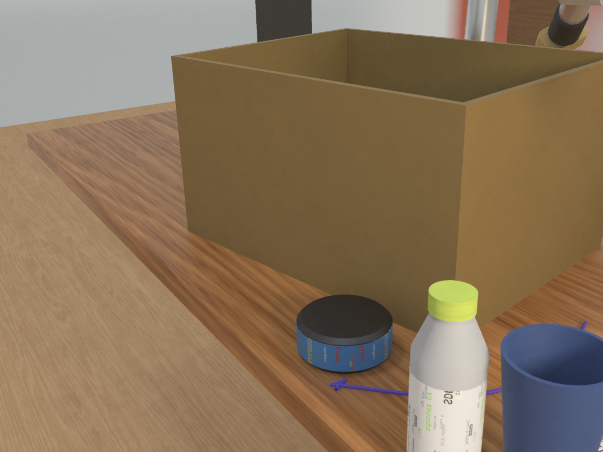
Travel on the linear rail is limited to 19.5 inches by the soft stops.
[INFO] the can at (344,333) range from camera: 23.3 inches
